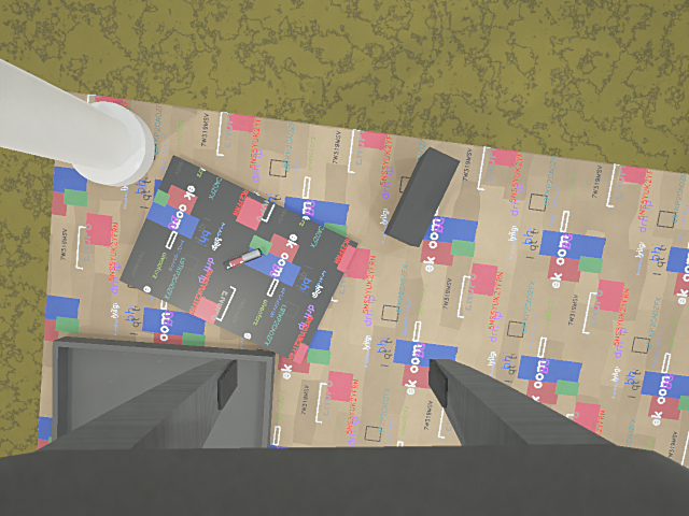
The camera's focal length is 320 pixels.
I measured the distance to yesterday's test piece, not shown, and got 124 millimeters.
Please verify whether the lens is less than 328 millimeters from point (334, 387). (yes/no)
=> no
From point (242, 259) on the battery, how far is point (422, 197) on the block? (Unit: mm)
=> Estimated: 209 millimeters.
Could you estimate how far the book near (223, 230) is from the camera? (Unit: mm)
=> It's 372 millimeters away.
